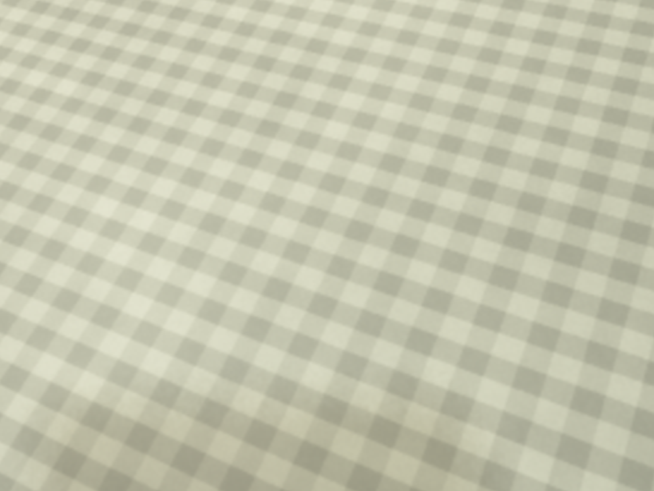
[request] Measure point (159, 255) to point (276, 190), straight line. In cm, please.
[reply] 3.2 centimetres.
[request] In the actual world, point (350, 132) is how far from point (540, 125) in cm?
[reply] 4.3 centimetres.
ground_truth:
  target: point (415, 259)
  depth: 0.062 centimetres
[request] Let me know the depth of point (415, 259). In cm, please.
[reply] 0.062 centimetres can't be right. It looks like about 19.3 centimetres.
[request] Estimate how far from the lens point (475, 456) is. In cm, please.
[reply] 16.9 centimetres.
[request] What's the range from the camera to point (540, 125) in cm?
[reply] 21.4 centimetres.
